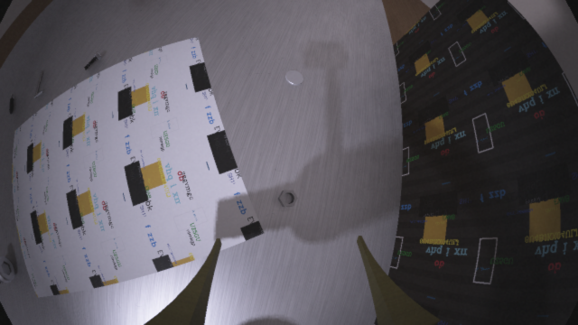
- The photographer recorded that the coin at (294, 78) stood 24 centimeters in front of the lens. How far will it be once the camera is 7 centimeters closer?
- 17 centimeters
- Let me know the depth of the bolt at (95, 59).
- 16 centimeters
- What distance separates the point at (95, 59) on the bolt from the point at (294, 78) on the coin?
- 29.9 centimeters
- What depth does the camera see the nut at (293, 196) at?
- 19.9 centimeters
